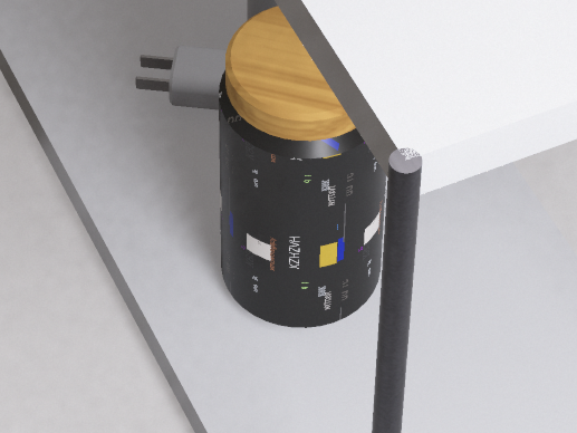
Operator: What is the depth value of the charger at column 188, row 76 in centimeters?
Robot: About 110.9cm.
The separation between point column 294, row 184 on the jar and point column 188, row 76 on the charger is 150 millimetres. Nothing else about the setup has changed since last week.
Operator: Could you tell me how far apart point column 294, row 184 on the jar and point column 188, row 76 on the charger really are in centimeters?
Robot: I'll go with the given 15cm.
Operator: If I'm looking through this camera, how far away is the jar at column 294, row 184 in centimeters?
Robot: It's 96.2cm away.
